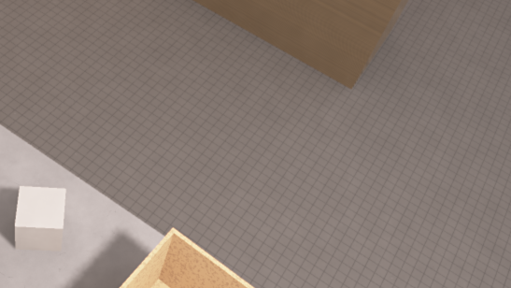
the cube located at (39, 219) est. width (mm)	56
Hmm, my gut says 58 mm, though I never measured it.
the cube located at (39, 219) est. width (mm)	56
